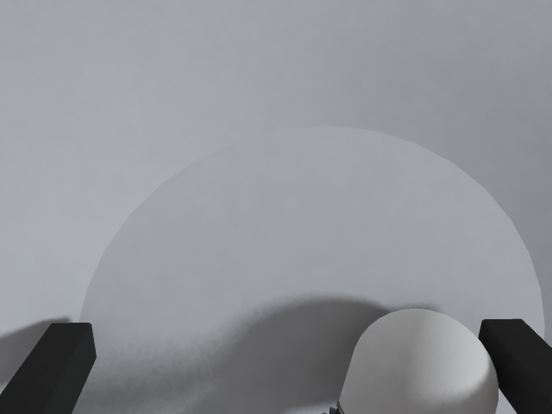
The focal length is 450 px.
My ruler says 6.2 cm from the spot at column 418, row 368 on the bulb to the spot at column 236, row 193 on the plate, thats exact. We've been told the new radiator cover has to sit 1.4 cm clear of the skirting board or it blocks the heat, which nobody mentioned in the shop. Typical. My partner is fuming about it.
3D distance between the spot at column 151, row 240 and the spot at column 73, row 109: 4 cm
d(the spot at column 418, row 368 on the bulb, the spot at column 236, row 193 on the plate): 6.2 cm
